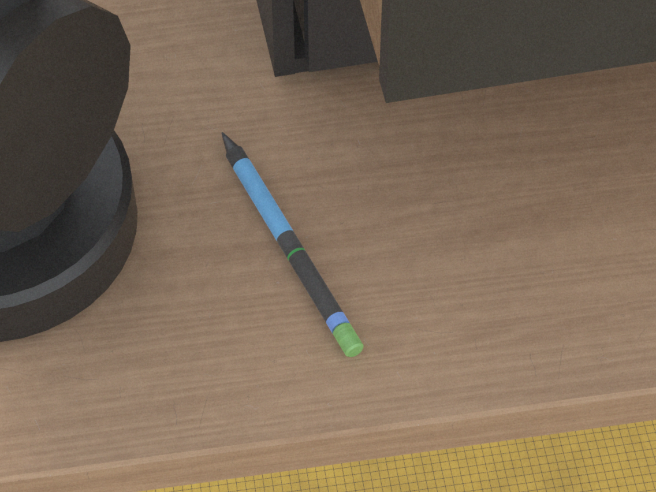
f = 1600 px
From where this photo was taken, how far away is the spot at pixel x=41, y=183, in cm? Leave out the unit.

68.2

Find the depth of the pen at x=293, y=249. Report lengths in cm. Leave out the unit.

76.4

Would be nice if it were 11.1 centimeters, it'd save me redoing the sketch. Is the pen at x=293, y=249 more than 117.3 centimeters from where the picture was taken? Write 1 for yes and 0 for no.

0

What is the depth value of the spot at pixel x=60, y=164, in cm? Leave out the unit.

68.8

